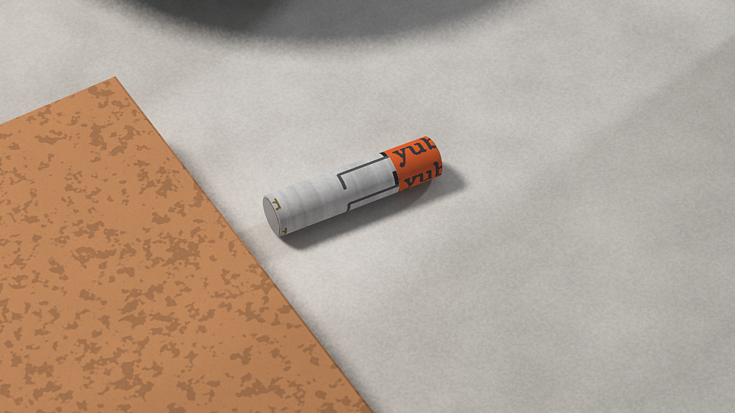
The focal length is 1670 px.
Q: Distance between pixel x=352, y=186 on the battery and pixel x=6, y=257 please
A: ~83 millimeters
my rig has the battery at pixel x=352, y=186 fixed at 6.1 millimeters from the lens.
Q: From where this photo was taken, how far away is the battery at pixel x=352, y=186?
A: It looks closer to 399 millimeters, so I'd double-check that 6.1 millimeters.
